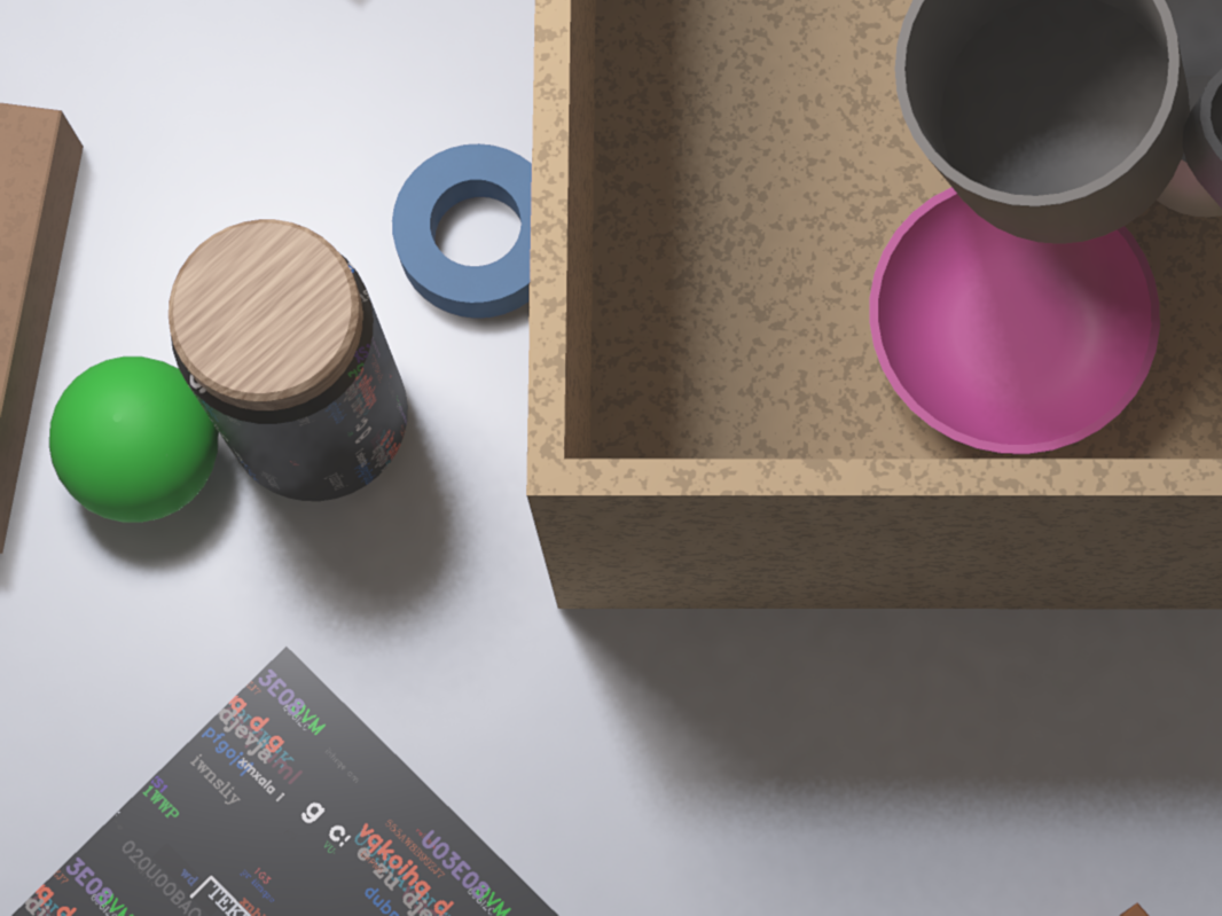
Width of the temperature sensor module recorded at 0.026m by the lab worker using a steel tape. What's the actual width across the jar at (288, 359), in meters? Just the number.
0.061
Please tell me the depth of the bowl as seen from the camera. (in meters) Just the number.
1.03
